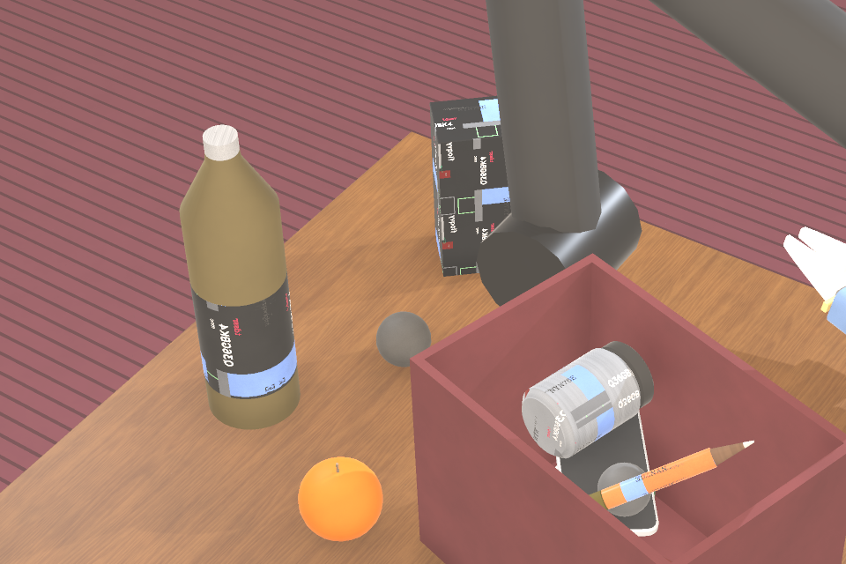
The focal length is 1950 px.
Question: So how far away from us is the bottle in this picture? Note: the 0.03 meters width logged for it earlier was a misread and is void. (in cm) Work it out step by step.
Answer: Actual size ≈ 8.6 cm
Endpoints: (190, 282), (287, 271)
Size in pixels = √((287 − 190)² + (282 − 271)²) = 98 px
Depth = focal length × actual size / size in pixels = 1950 × 8.6 / 98 = 171.1 cm
